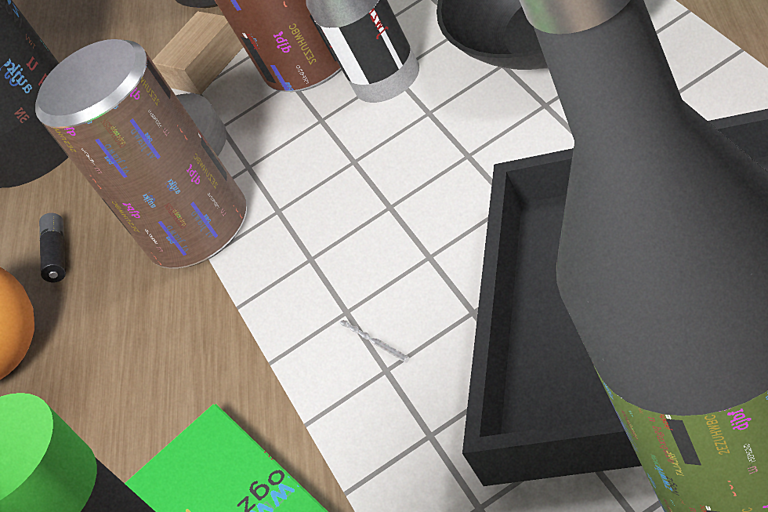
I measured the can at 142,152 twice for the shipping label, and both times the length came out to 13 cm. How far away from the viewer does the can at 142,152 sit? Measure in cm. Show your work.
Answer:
True size = 13.0 cm (from the question)
Edge pixels: (70, 55), (217, 252)
Size in pixels = sqrt((217 - 70)^2 + (252 - 55)^2) = 246 px
Focal length: about 1380 px
Distance from the camera = focal length * true size / size in pixels = 1380 * 13.0 / 246 = 72.9 cm
